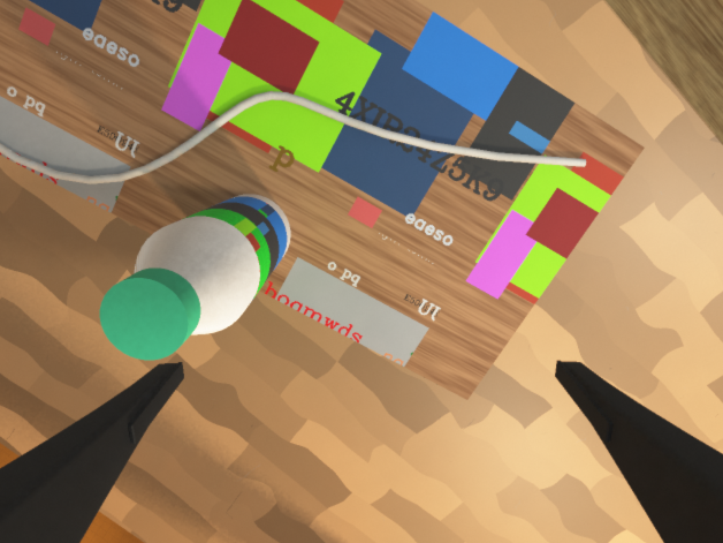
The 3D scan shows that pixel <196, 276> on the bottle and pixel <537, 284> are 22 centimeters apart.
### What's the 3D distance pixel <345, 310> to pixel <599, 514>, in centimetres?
24.9 centimeters

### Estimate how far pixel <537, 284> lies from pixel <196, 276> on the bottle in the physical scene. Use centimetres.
22 centimeters

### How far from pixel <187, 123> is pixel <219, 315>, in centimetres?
15.1 centimeters

